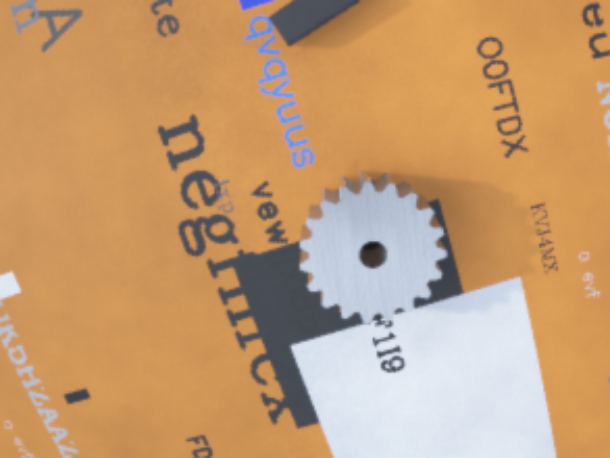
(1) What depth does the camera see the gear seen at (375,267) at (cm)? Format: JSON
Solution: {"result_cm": 25.1}
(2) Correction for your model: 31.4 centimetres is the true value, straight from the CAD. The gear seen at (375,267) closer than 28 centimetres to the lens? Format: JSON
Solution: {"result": false}
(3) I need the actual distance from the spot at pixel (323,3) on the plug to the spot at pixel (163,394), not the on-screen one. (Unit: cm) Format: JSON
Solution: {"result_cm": 23}
